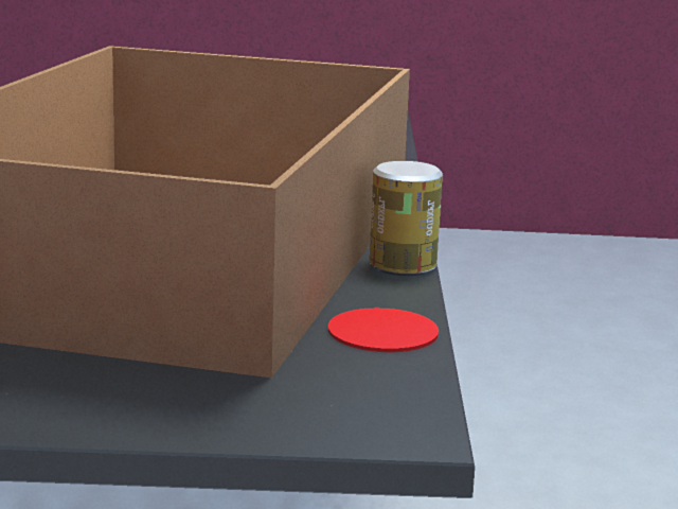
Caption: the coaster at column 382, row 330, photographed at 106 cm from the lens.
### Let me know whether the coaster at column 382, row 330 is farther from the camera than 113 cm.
Nope

